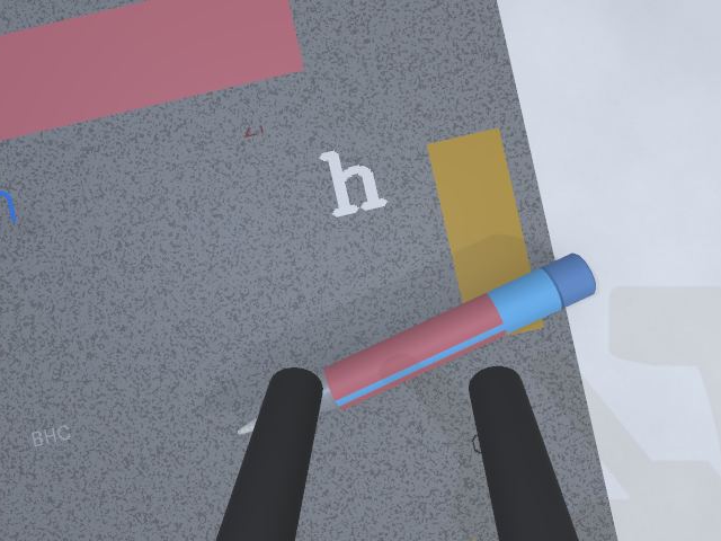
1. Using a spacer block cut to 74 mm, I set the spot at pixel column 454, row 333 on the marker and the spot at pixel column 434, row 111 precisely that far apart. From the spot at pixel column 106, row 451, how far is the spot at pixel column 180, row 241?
approx. 76 mm
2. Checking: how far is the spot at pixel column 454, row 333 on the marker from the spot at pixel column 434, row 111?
74 mm
